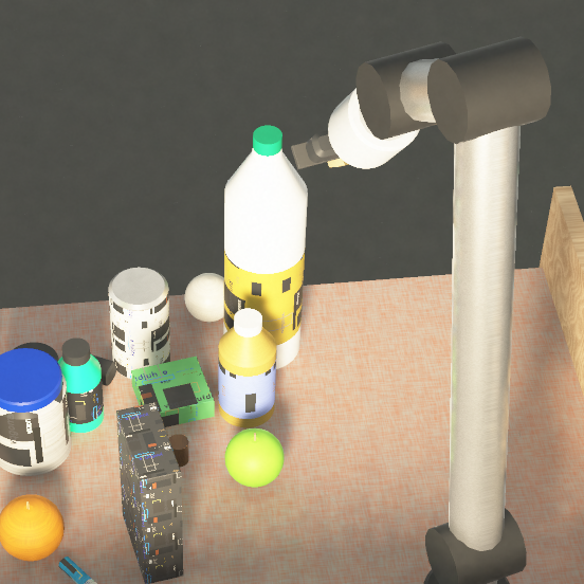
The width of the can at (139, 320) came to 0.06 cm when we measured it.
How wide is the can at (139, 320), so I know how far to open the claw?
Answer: About 0.06 metres, going by the photo. Is 0.06 cm a typo?
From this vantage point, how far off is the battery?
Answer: approx. 1.88 metres
